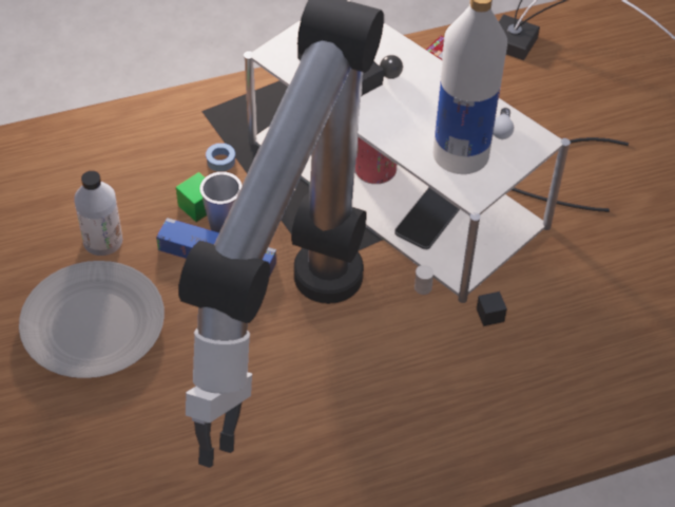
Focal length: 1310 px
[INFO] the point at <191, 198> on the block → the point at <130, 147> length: 0.2 m.
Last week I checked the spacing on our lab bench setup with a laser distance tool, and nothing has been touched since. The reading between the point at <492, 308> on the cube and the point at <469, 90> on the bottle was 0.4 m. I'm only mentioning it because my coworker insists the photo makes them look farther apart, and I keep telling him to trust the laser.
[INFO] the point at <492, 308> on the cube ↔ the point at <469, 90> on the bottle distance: 0.4 m.
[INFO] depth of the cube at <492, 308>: 2.2 m.
